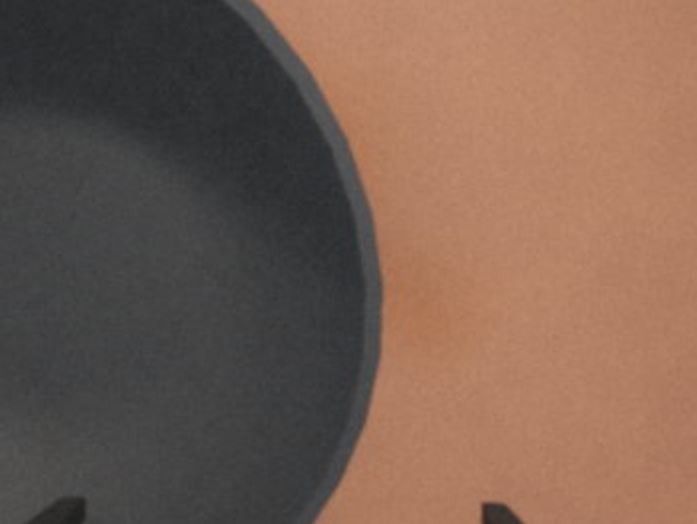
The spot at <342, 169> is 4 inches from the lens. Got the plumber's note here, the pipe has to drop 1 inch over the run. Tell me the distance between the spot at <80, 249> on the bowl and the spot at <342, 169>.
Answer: approx. 3.1 inches
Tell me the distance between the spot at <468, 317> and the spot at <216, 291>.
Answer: approx. 2.6 inches
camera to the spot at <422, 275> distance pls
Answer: approx. 5.8 inches
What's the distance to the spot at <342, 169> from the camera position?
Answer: 4 inches
